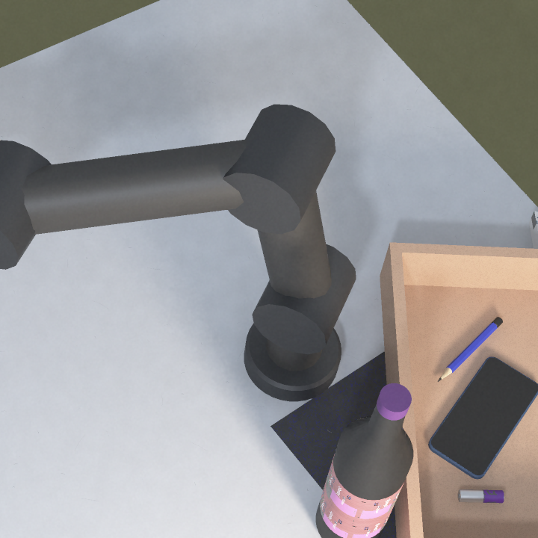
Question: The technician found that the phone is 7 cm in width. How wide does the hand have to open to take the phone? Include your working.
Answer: Physical size ≈ 7.0 cm (as stated)
There's nothing to calculate: the width is 7.0 cm.
